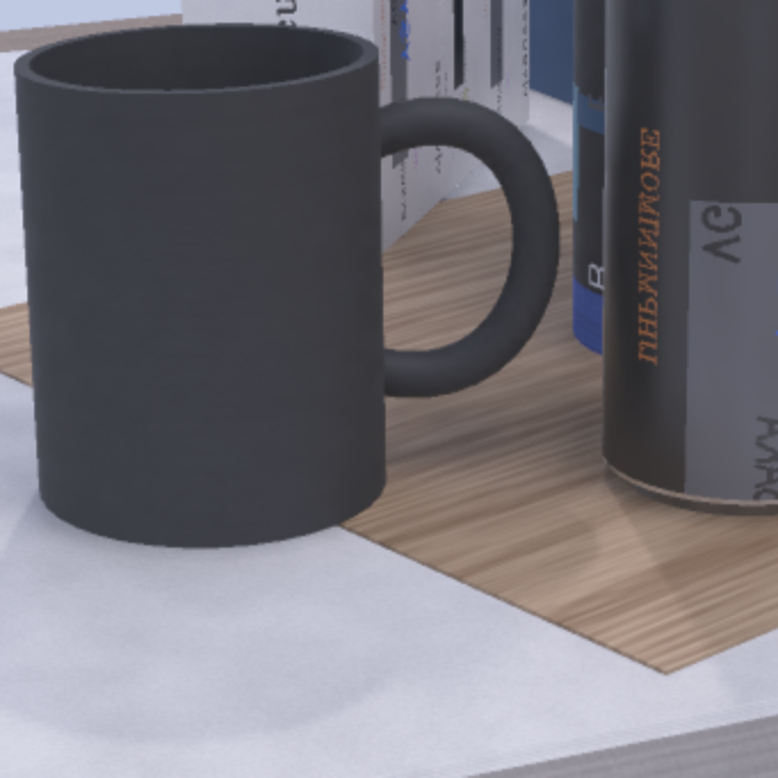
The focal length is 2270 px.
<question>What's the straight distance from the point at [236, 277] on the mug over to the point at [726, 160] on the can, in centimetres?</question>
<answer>9.5cm.</answer>
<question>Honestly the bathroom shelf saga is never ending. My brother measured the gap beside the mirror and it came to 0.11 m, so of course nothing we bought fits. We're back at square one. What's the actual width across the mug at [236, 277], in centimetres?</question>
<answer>10.9cm.</answer>
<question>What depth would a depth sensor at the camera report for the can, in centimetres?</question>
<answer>42.8cm.</answer>
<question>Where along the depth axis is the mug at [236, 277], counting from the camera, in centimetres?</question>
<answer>43.2cm.</answer>
